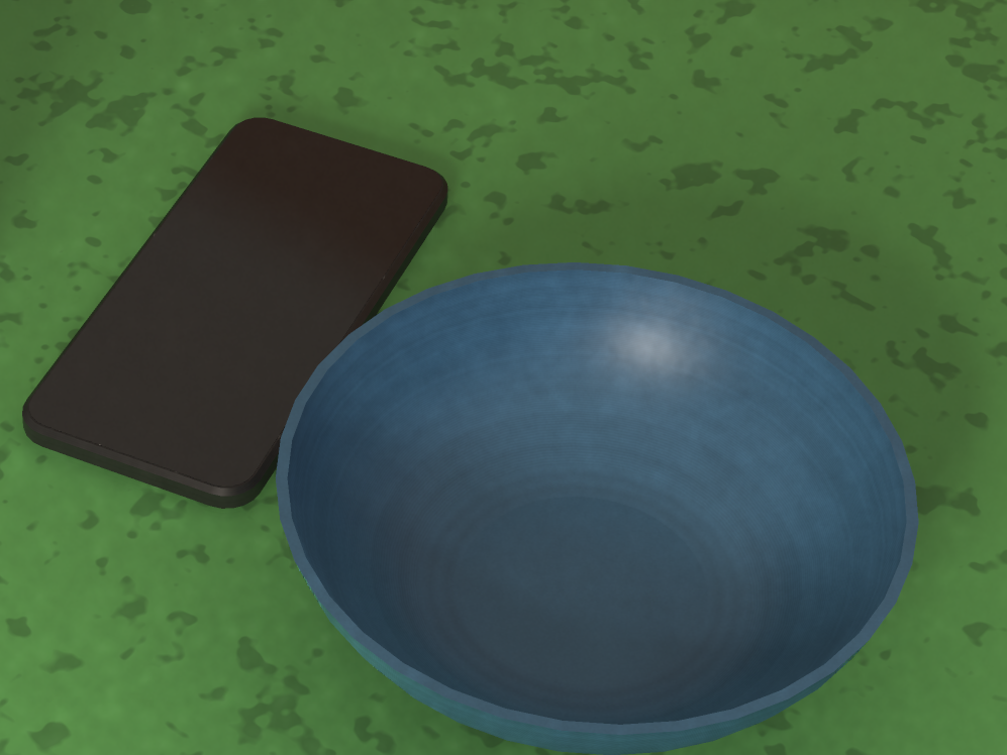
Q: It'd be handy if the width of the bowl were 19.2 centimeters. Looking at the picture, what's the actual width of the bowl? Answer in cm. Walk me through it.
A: Distance: about 71.2 cm
Edge pixels: (277, 486), (917, 531)
Span in the image = sqrt((917 - 277)^2 + (531 - 486)^2) = 642 px
Focal length: about 2840 px
Physical span = distance * span in the image / focal length = 71.2 * 642 / 2840 = 16.1 cm
